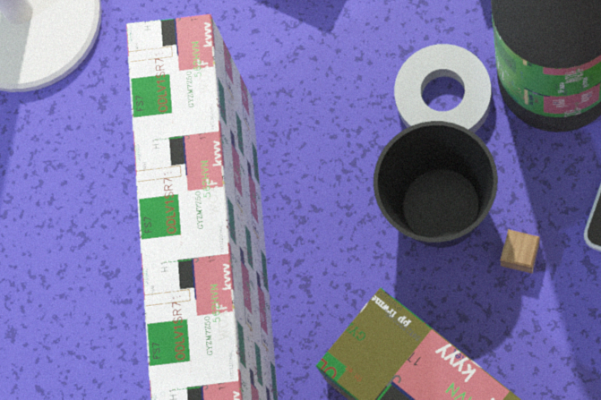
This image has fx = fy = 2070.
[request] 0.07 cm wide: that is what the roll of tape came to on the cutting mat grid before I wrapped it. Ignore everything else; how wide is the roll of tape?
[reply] Roughly 0.07 meters. The 0.07 cm figure must have the wrong number or unit.
